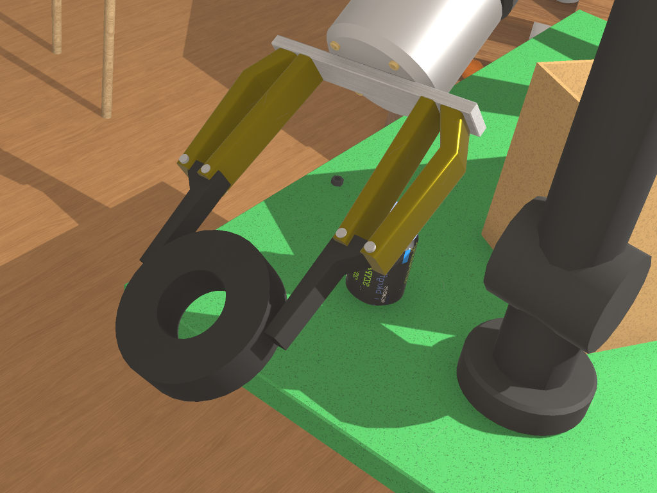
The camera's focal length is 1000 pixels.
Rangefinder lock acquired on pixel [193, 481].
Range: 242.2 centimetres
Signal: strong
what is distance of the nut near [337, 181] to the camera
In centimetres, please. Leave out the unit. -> 153.1
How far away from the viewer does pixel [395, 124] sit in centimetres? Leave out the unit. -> 171.5
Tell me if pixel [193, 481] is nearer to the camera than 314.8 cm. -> yes
